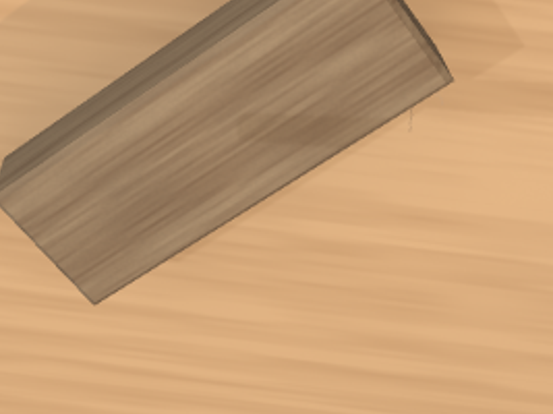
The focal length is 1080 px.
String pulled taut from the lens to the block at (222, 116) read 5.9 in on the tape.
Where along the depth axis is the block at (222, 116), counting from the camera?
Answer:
5.9 in.
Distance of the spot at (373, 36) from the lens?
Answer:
5.7 in.
